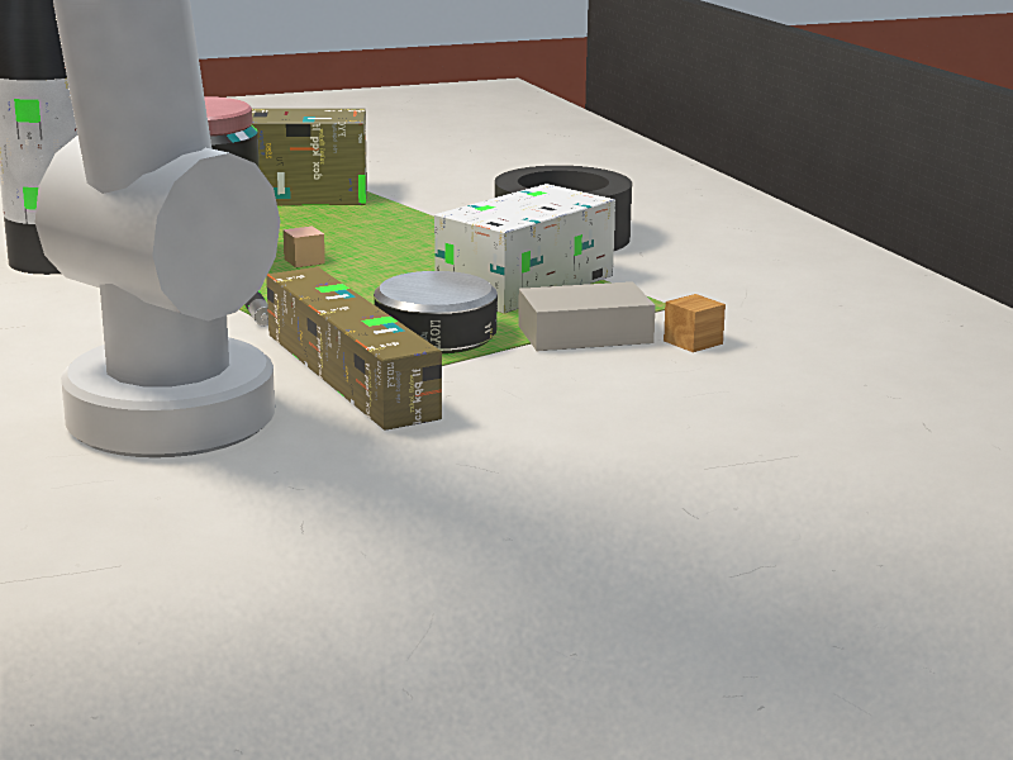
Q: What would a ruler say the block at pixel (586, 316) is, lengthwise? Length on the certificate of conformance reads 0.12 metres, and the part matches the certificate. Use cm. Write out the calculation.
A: Actual size: about 12.0 cm (your figure)
So the length is 12.0 cm.
